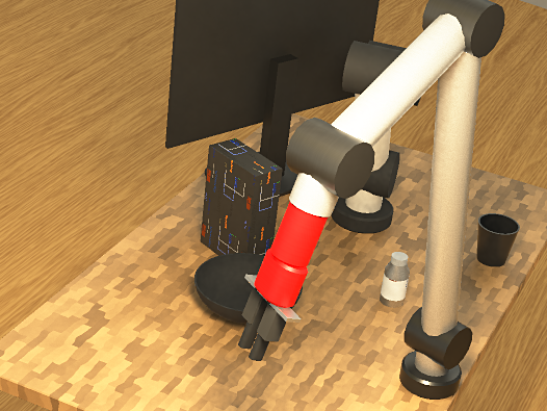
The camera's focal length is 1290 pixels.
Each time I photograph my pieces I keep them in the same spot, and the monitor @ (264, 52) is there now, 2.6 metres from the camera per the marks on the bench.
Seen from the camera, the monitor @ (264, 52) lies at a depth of 2.6 metres.
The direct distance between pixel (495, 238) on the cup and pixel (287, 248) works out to 0.93 metres.
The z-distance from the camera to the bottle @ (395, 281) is 2.35 metres.
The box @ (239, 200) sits 2.38 metres from the camera.
